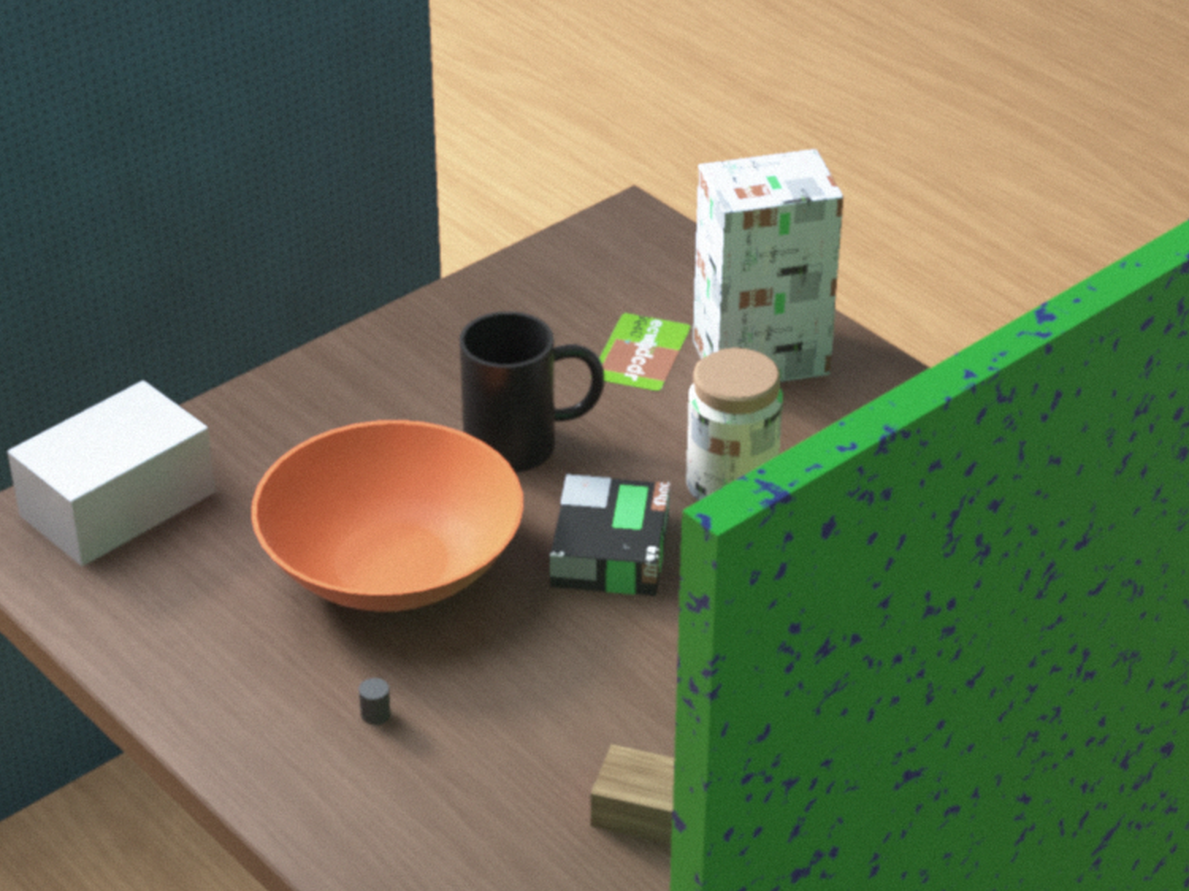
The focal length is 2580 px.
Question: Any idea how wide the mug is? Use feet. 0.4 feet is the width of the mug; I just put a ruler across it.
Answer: 0.4 feet

